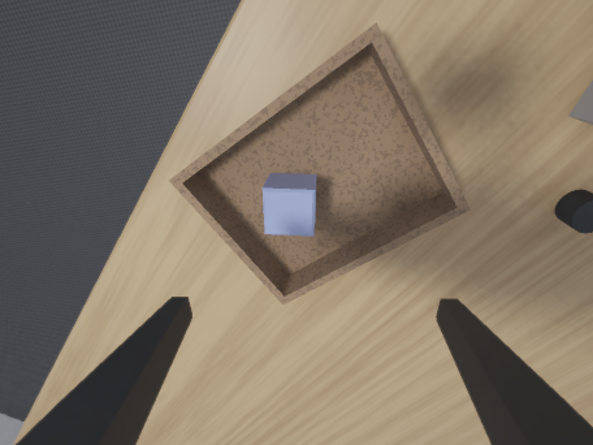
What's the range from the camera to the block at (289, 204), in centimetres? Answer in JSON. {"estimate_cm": 16.6}
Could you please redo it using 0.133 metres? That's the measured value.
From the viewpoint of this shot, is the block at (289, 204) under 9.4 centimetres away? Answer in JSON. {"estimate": false}
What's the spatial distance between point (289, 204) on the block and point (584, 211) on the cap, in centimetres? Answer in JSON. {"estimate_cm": 13.8}
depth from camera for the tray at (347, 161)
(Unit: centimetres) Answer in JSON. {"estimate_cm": 14.5}
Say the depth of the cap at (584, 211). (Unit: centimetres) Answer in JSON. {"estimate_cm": 13.5}
